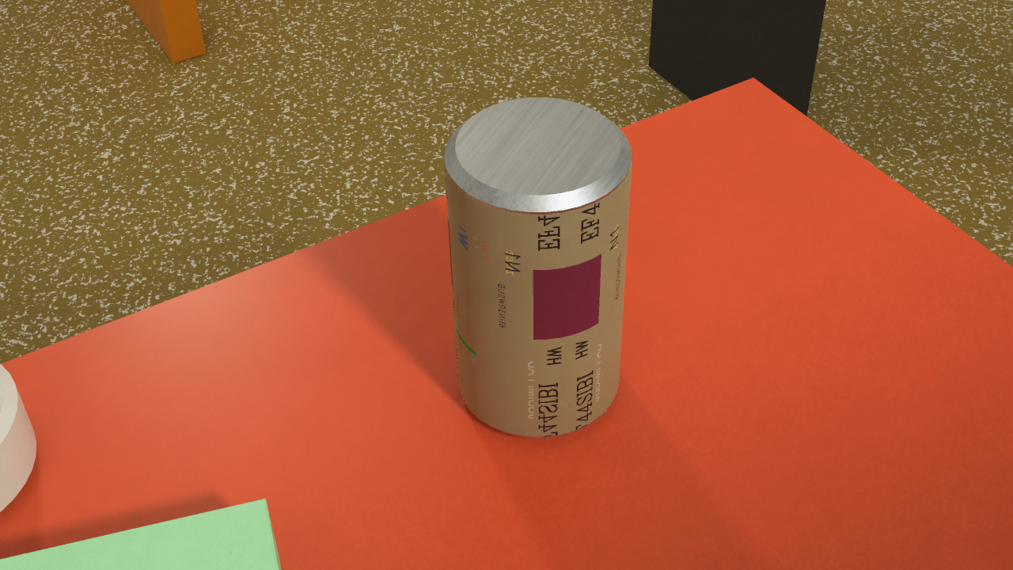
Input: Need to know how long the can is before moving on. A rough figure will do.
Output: roughly 13 cm
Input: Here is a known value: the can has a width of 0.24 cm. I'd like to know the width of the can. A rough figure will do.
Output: 0.24 cm can't be right. It looks like about 6 cm.
